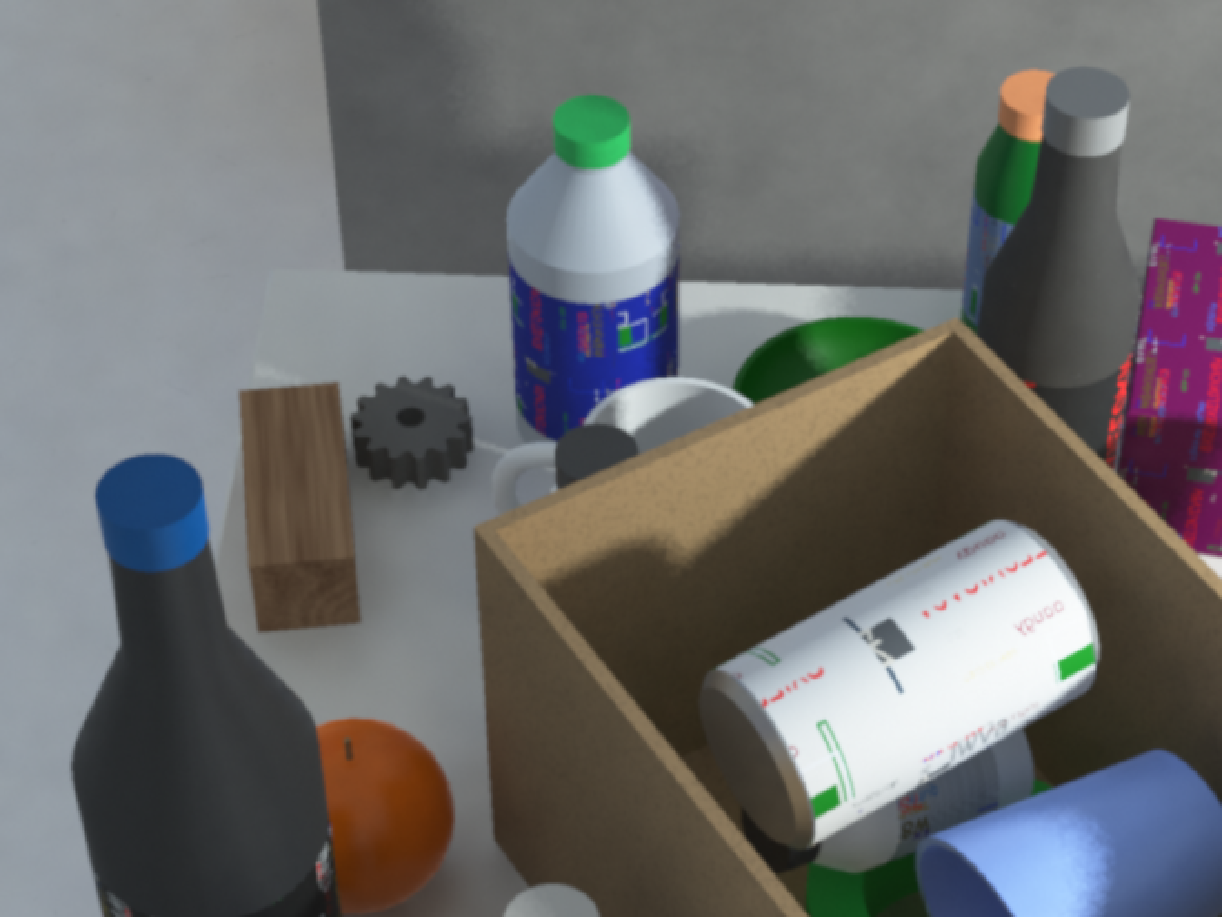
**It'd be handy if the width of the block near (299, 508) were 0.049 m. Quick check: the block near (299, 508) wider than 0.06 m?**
No.

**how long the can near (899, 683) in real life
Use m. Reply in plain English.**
Looks like 0.133 m.

